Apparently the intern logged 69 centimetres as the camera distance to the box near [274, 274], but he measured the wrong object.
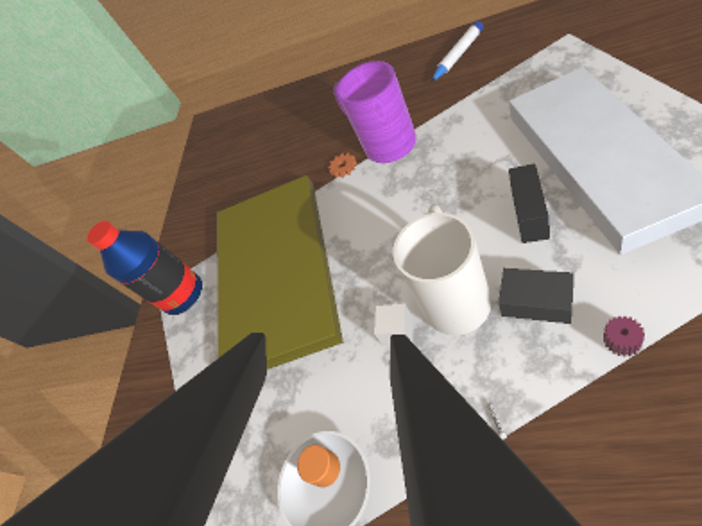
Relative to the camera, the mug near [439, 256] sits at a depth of 47.3 centimetres.
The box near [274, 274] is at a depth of 56.4 centimetres.
